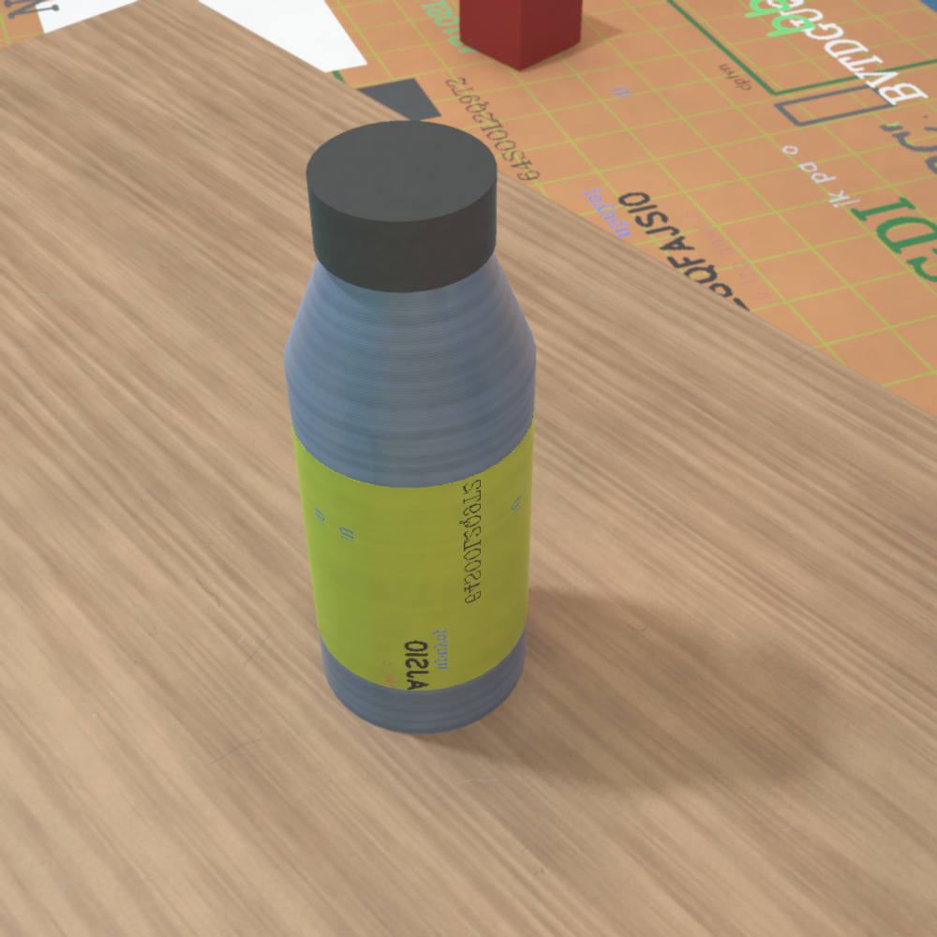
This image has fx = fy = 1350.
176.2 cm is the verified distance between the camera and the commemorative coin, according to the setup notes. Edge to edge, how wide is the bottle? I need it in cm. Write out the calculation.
Depth ~ 23.8 cm
Edge pixels: (291, 427), (533, 427)
Apparent span = 533 - 291 = 242 px
Real span = depth * apparent span / focal length = 23.8 * 242 / 1350 = 4.3 cm
